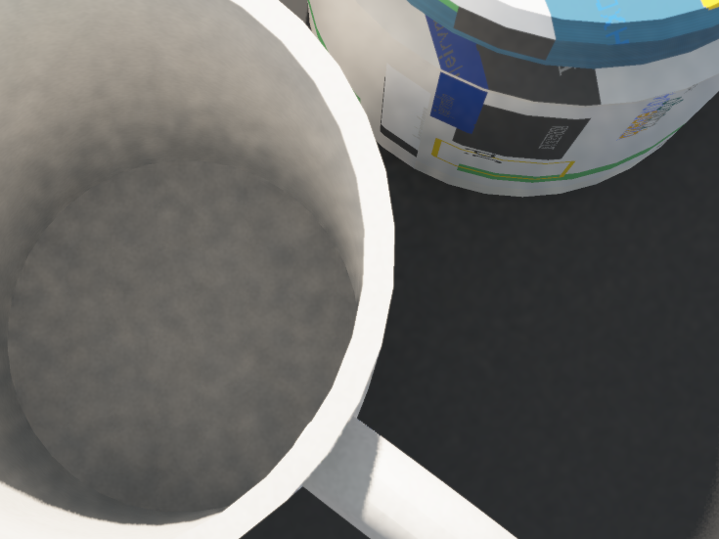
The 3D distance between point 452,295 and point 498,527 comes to 0.1 m.
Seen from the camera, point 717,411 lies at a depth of 0.25 m.
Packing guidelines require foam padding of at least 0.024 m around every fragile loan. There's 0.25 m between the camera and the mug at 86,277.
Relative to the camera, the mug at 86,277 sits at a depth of 0.25 m.
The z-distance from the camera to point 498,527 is 0.16 m.
